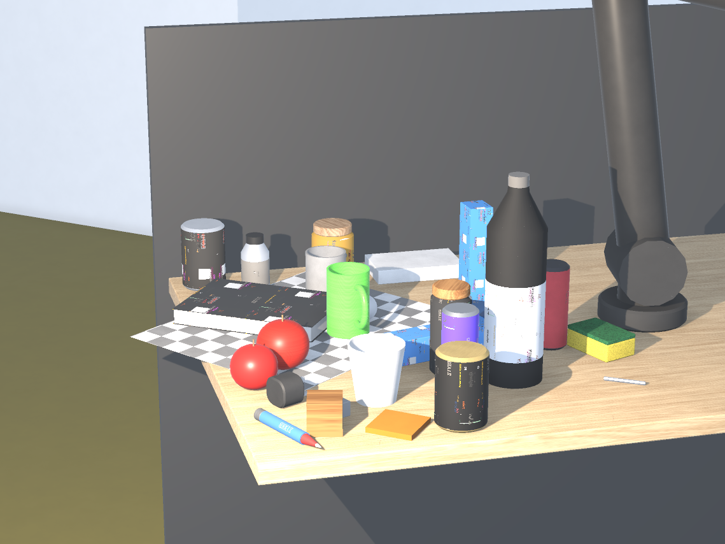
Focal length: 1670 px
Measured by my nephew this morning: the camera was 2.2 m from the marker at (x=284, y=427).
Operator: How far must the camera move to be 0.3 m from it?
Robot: 1.9 m.
